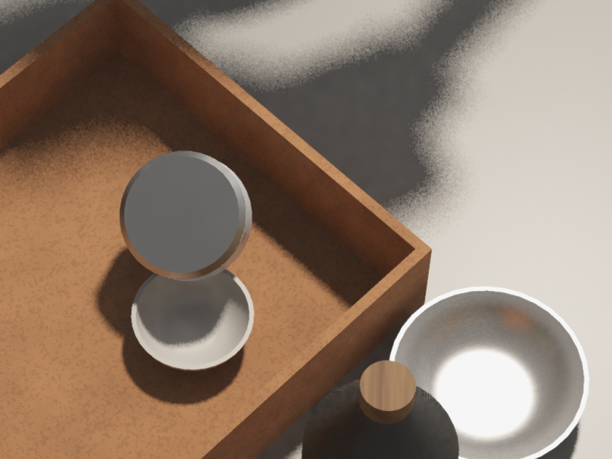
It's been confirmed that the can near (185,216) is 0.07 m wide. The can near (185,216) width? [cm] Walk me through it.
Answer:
Real size = 7.0 cm (as stated)
There's nothing to calculate: the width is 7.0 cm.
